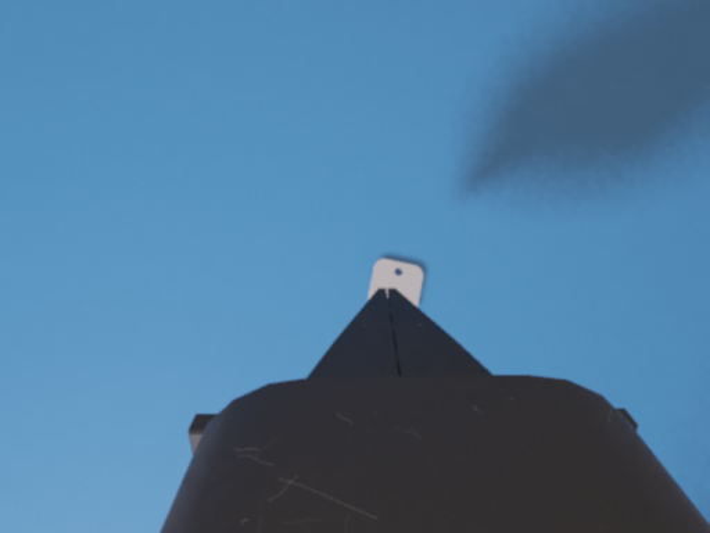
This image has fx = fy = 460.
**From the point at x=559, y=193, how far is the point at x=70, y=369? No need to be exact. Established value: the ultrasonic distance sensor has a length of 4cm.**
25cm

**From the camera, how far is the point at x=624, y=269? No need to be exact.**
23cm

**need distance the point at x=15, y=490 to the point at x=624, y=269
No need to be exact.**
30cm

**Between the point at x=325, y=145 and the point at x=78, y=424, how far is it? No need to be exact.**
17cm

